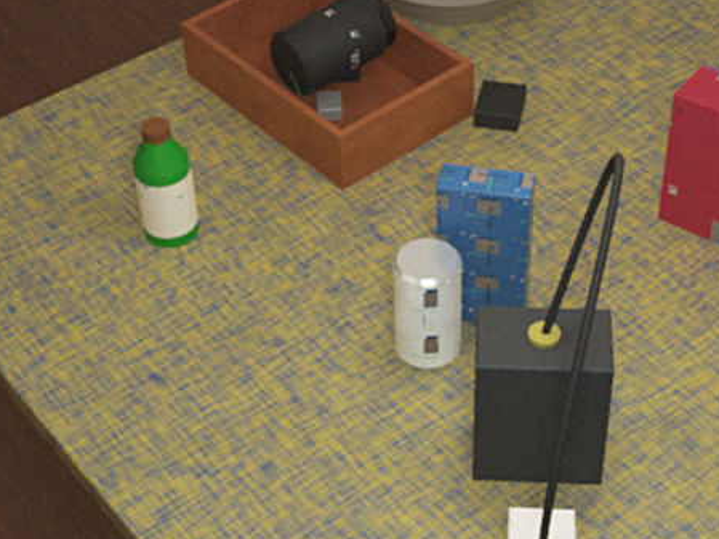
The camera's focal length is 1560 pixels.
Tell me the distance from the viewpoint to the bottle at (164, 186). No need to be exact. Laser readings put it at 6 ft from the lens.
6 ft

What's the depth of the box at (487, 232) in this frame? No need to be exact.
6 ft

